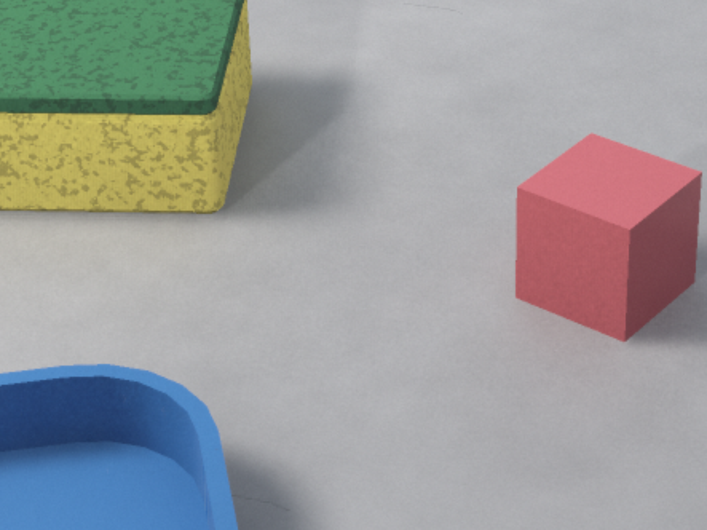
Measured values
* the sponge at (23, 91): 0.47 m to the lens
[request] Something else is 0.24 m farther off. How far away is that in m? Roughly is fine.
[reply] 0.71
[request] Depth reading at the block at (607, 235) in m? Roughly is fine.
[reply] 0.43
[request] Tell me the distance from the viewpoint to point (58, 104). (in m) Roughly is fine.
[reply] 0.47
